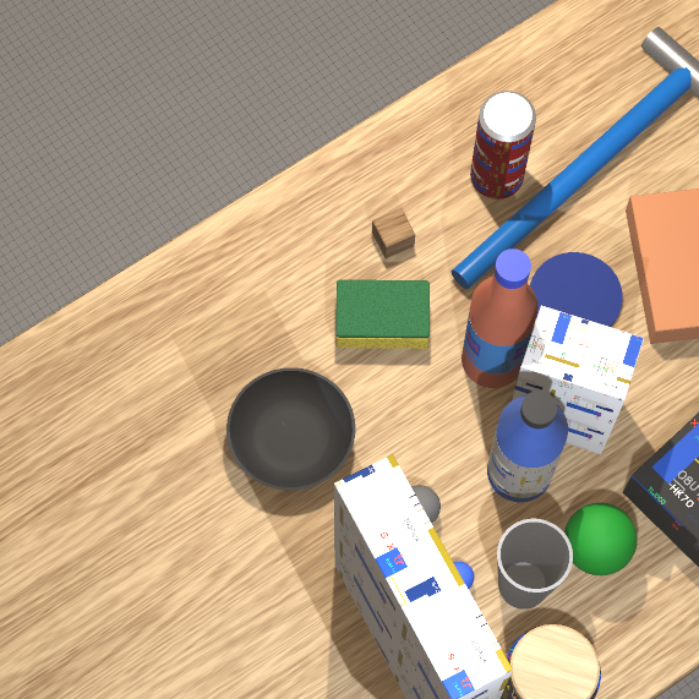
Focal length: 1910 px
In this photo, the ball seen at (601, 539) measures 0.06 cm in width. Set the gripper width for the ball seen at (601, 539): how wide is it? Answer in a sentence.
About 0.06 m, going by the photo. Is 0.06 cm a typo?
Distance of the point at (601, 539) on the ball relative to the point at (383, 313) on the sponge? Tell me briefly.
0.3 m
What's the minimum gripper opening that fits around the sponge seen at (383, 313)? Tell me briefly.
Somewhere near 0.09 m.
